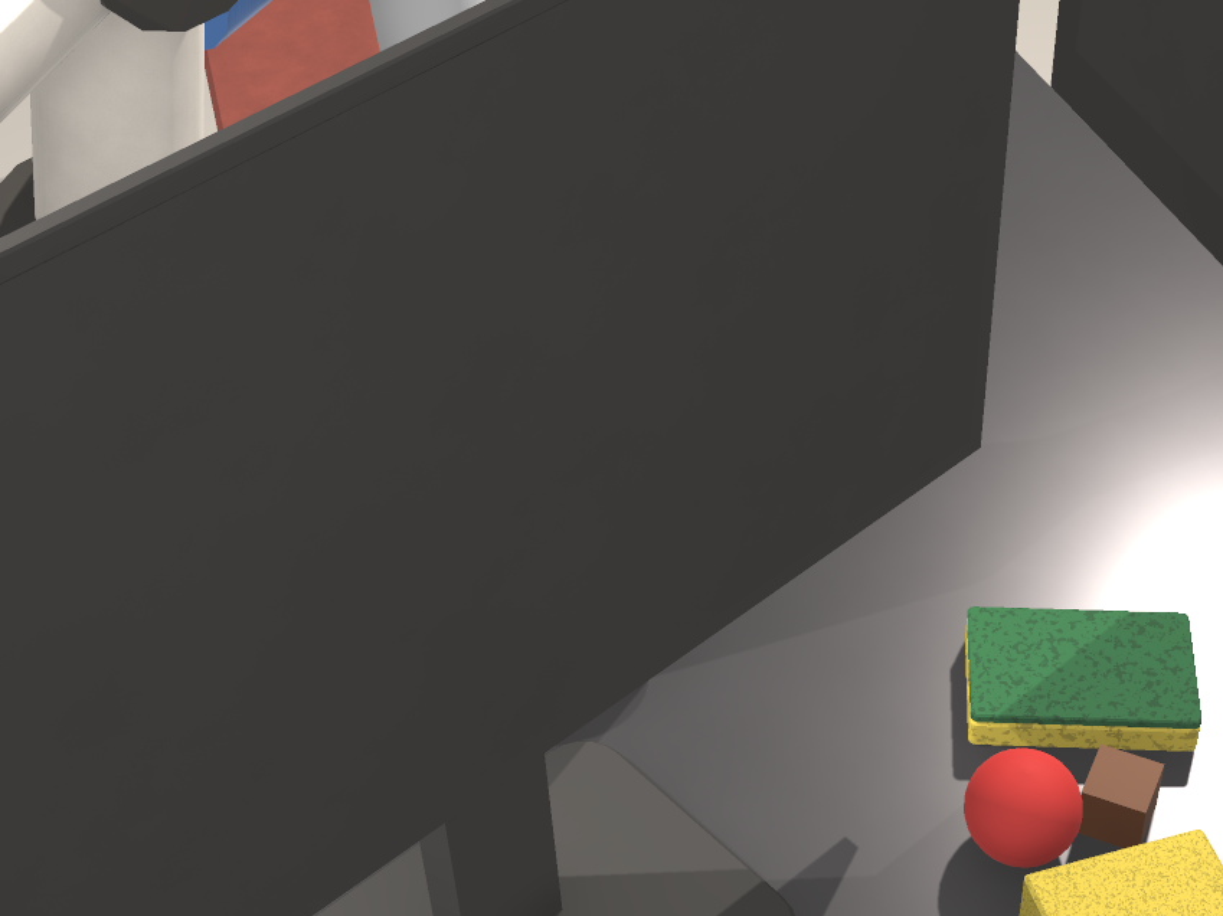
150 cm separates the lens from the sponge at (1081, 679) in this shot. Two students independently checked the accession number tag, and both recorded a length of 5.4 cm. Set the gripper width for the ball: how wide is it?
approx. 7.2 cm
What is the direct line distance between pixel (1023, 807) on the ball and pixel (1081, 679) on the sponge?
approx. 14.6 cm
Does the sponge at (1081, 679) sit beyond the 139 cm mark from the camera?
yes
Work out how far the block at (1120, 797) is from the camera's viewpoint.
approx. 141.7 cm
